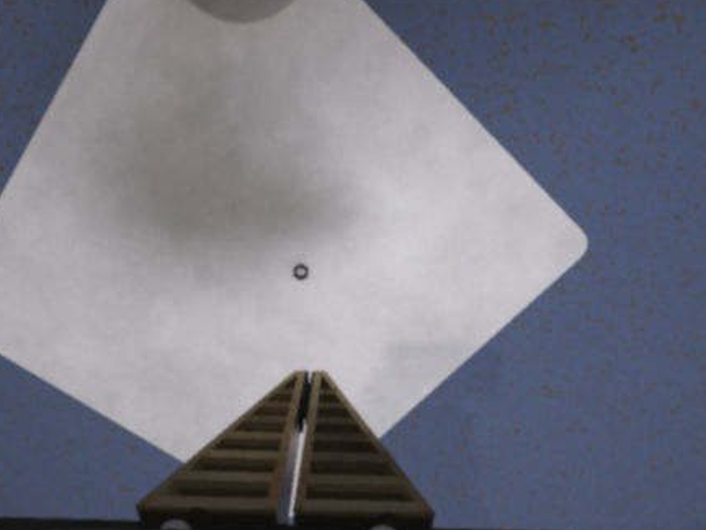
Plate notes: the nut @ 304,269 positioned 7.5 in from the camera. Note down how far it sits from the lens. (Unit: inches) 7.5
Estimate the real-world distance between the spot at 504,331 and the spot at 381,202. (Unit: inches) 4.1
